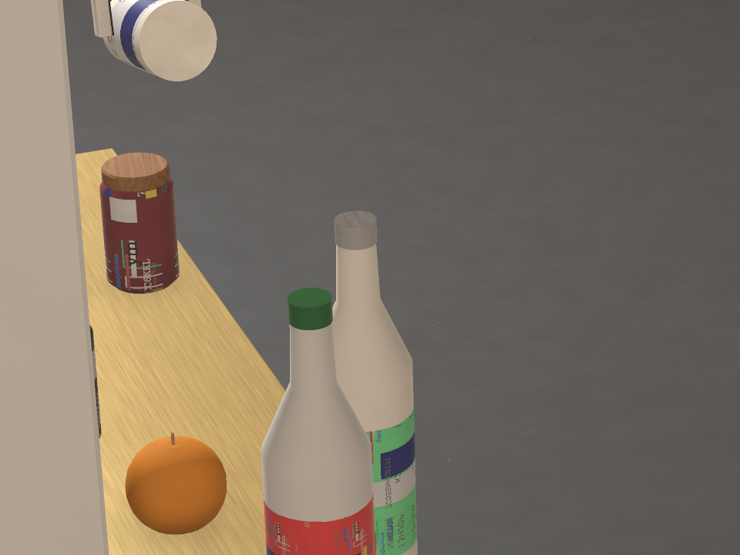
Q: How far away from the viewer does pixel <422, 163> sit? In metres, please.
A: 4.28 m.
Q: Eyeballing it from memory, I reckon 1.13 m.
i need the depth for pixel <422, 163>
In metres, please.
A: 4.28 m.
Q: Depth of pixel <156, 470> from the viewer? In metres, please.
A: 2.08 m.
